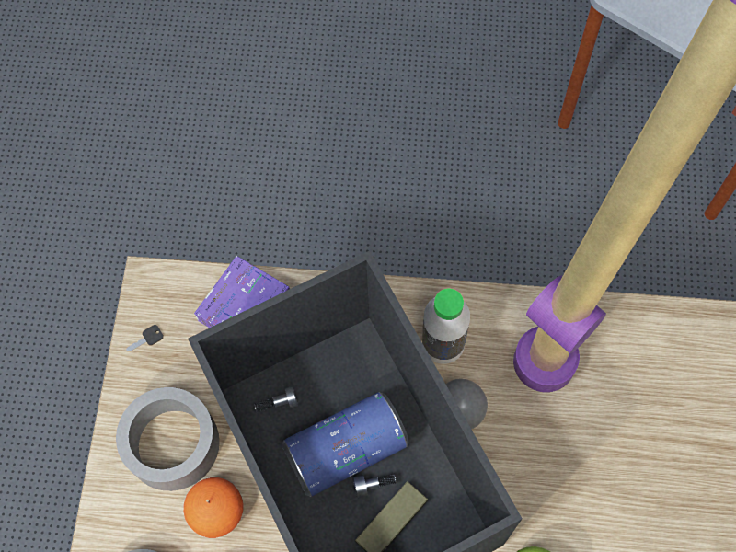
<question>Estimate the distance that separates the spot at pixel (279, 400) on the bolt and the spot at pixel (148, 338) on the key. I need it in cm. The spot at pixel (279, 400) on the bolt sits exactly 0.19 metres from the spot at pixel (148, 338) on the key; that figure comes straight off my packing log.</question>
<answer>It comes to 19 centimetres.</answer>
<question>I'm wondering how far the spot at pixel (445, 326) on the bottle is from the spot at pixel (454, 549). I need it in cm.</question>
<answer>I get 26.6 centimetres.</answer>
